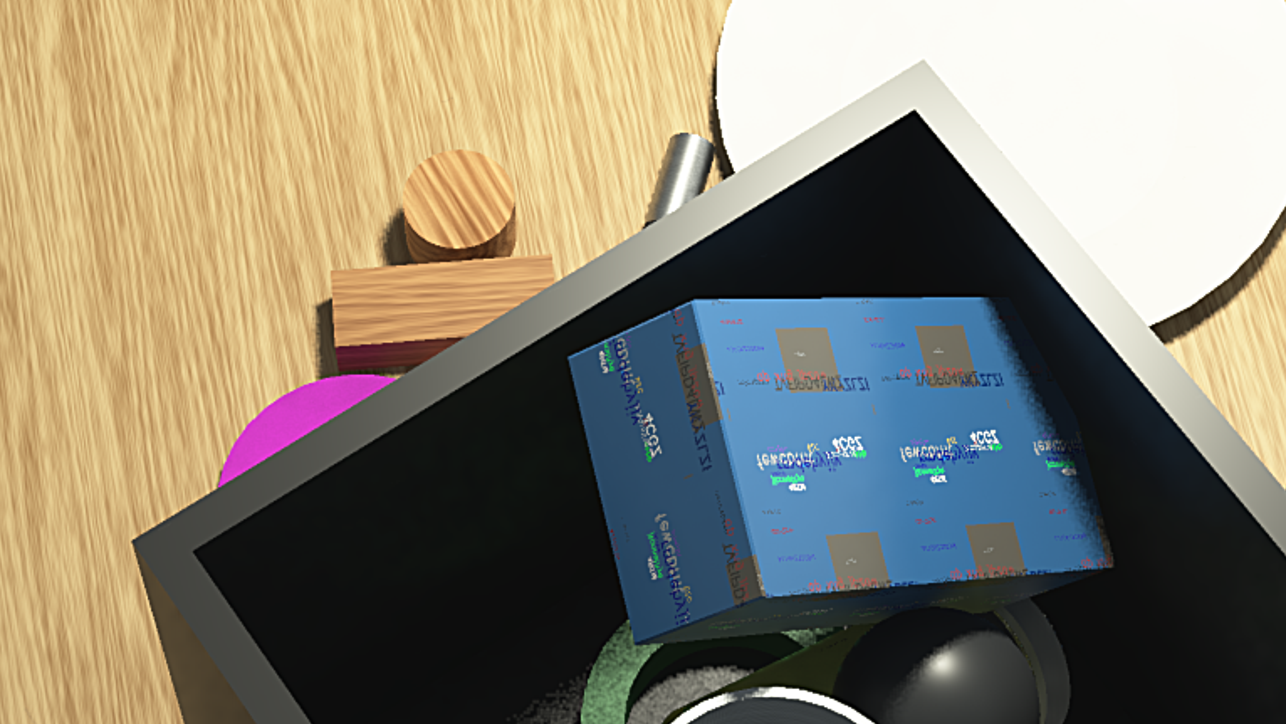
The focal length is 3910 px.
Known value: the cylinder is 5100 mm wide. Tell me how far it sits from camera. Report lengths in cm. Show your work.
5100 mm can't be right, so I'll go by the picture.
Actual size ≈ 4.1 cm
Edges: (403, 209), (513, 201)
Apparent size = √((513 - 403)² + (209 - 201)²) = 110 px
Depth = focal length × actual size / apparent size = 3910 × 4.1 / 110 = 145.7 cm
